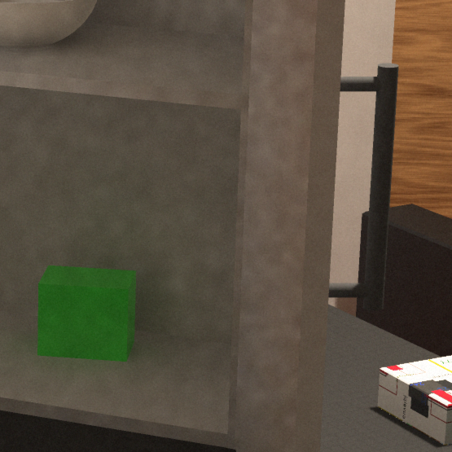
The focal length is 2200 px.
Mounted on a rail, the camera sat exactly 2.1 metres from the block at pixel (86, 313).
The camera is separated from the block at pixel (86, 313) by 2.1 metres.
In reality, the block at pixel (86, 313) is 0.1 metres wide.
